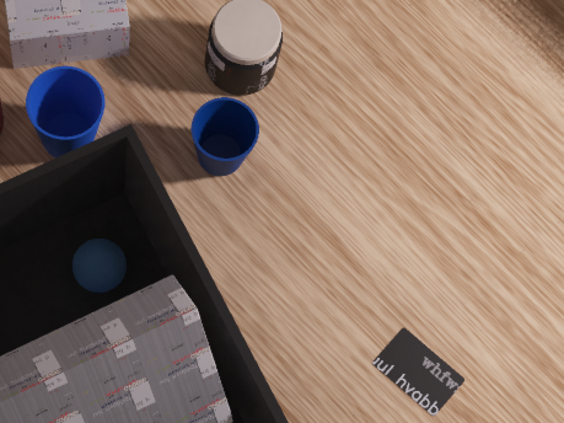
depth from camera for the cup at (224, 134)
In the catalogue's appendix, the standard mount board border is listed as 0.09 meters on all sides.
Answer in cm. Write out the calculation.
Actual size ≈ 7.0 cm
Opposite edges: (192, 136), (257, 136)
Apparent size = 257 - 192 = 65 px
Focal length ≈ 1550 px
Distance = focal length × actual size / apparent size = 1550 × 7.0 / 65 = 166.9 cm
